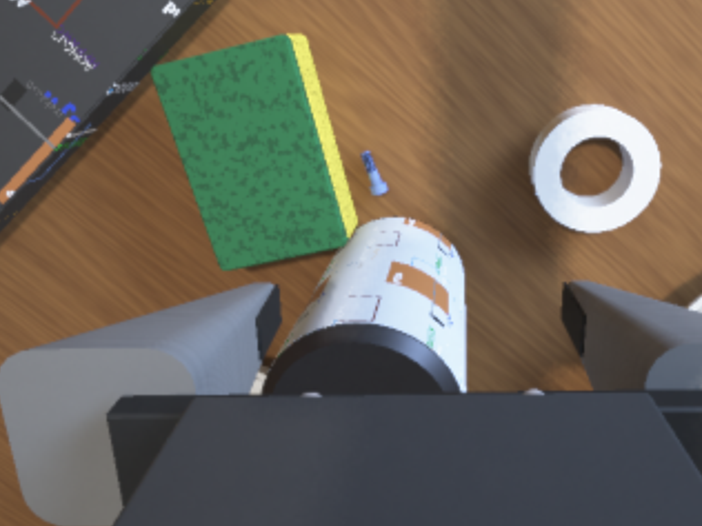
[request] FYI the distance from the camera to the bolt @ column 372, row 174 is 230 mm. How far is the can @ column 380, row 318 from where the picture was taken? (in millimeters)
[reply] about 155 mm
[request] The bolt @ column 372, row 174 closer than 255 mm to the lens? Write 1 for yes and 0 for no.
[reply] 1
